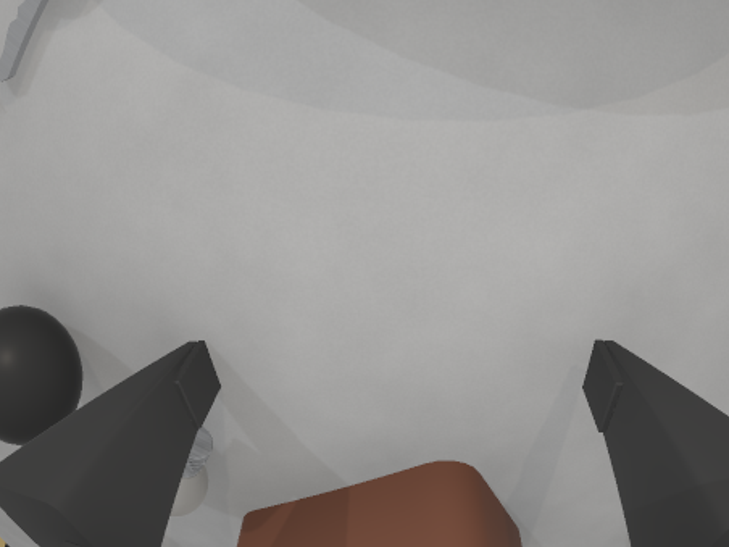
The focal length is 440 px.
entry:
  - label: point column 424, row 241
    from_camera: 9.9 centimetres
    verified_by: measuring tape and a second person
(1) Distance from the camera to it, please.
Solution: 9.9 centimetres.
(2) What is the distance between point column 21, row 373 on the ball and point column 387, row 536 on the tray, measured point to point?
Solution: 11.6 centimetres.
